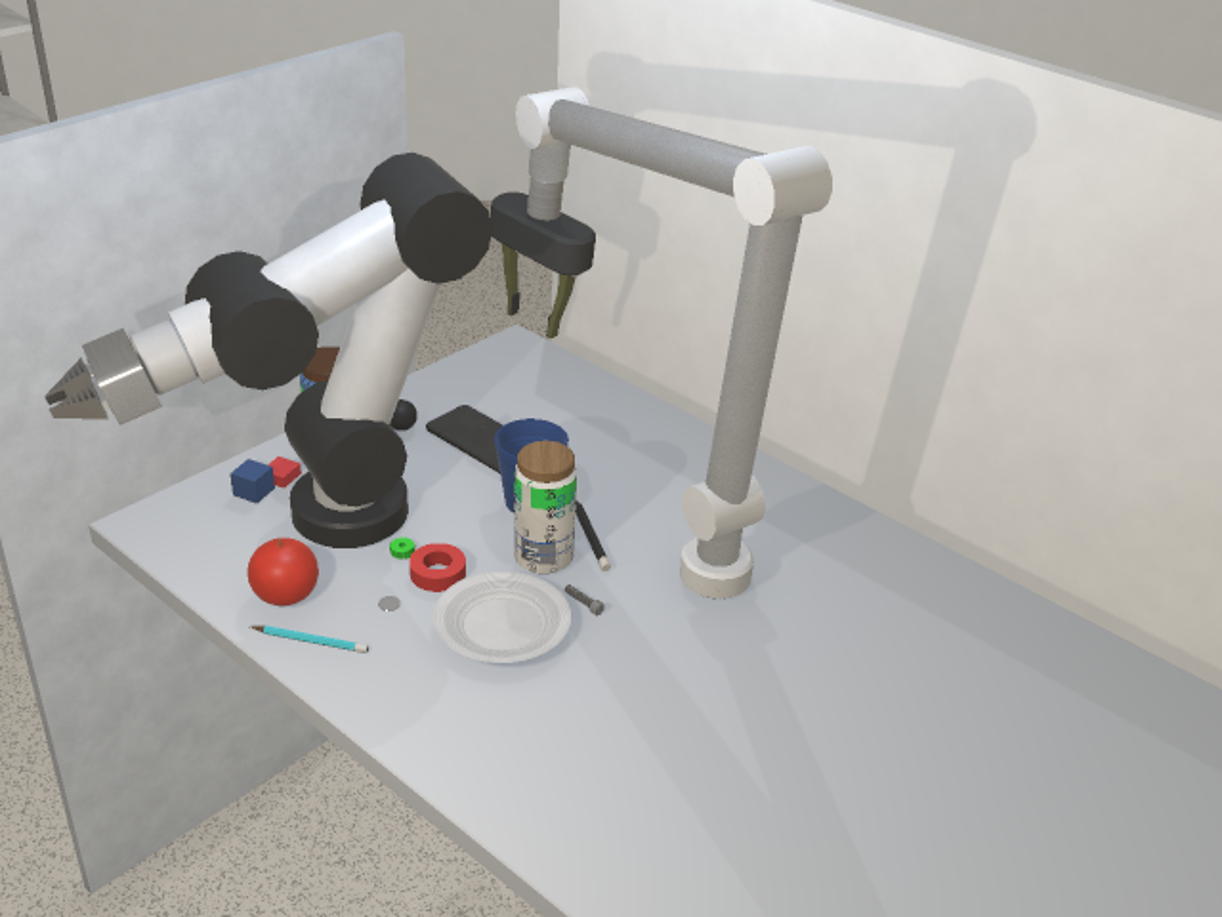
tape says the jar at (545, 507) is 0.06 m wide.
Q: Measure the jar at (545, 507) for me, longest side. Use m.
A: 0.14 m.
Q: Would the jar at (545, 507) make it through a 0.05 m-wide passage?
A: No.
